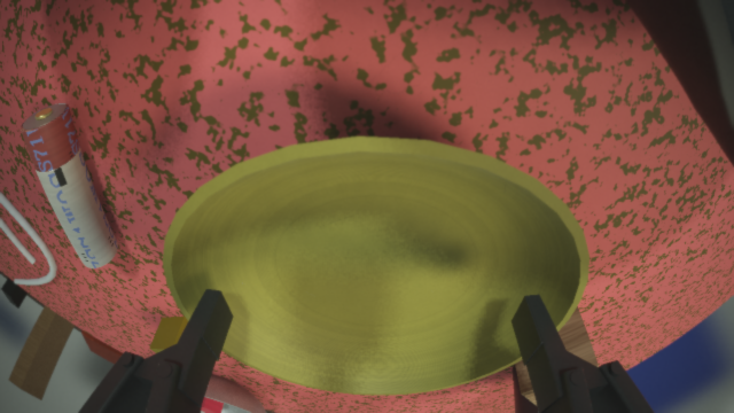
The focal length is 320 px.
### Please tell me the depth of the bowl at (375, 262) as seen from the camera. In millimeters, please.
Its depth is about 115 millimeters.

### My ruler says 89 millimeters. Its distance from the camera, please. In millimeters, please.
That's 89 millimeters.

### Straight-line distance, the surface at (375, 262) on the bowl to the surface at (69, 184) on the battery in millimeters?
I get 92 millimeters.

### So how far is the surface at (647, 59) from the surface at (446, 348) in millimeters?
It comes to 110 millimeters.

